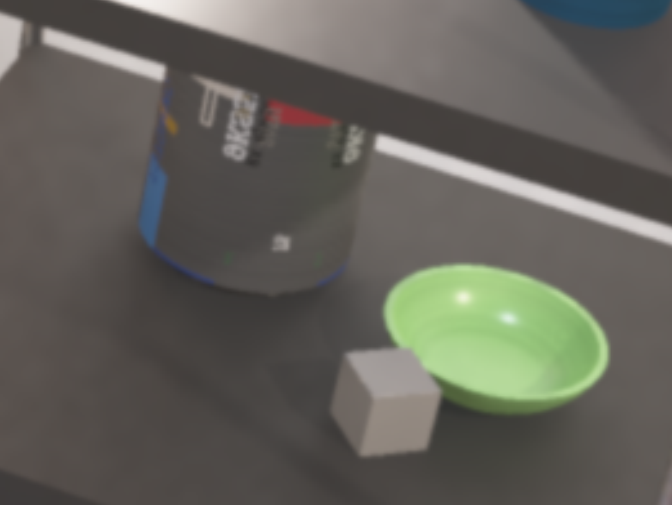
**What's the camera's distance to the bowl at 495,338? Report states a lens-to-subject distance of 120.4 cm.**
120.4 cm.

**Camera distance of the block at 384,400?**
111.6 cm.

